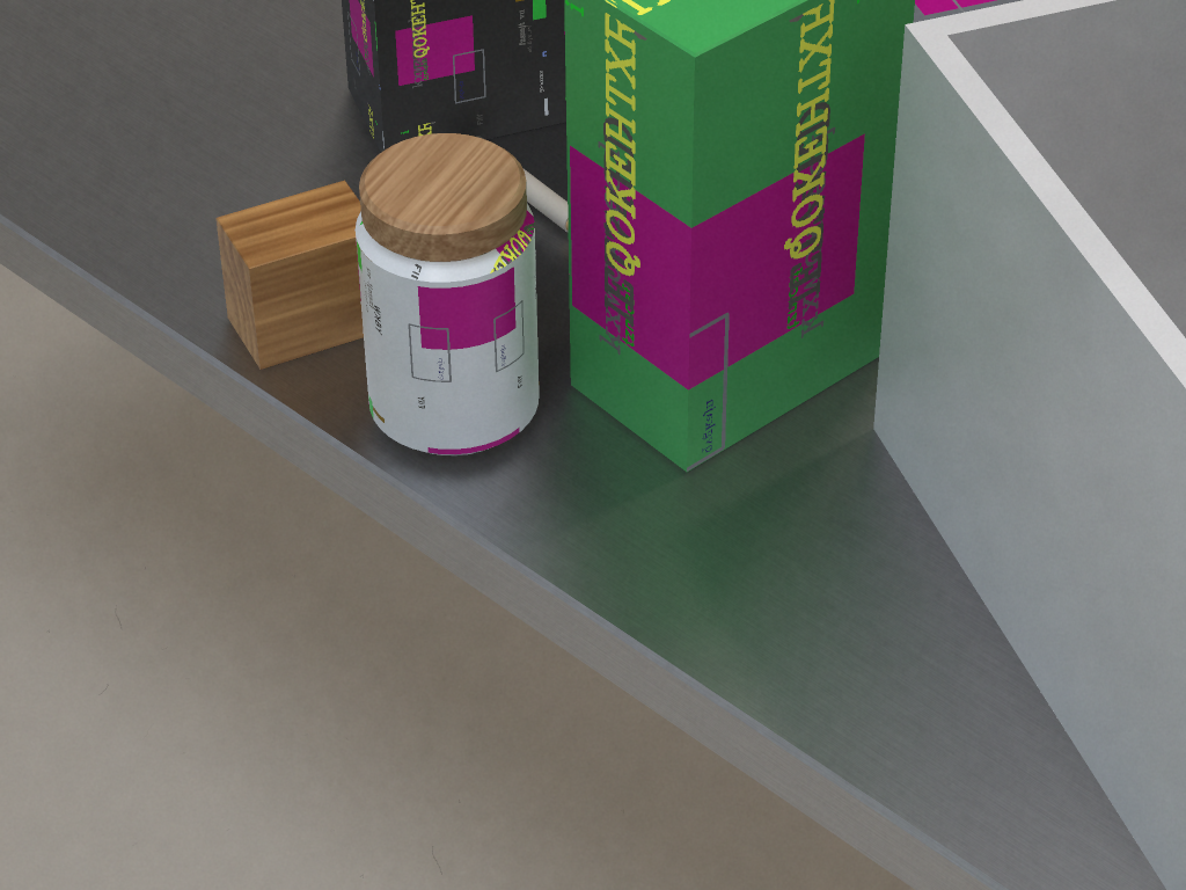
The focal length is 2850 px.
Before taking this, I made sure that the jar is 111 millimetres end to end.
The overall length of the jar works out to 111 millimetres.
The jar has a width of 59 millimetres.
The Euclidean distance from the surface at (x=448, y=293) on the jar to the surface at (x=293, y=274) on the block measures 92 millimetres.
